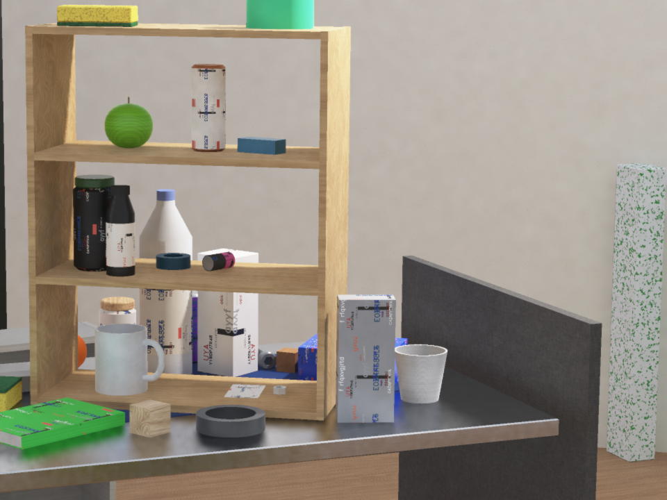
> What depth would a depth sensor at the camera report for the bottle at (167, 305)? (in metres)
2.99
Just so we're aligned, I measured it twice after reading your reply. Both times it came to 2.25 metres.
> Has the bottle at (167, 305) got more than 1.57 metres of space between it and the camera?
Yes.
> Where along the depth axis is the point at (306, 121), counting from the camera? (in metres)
4.61
